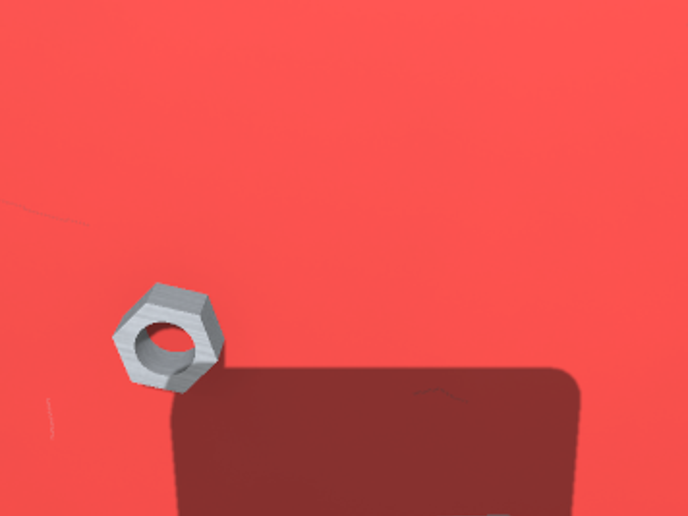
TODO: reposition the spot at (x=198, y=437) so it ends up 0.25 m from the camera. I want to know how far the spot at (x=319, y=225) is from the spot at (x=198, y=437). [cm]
5 centimeters
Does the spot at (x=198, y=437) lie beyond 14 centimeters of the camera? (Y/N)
Y
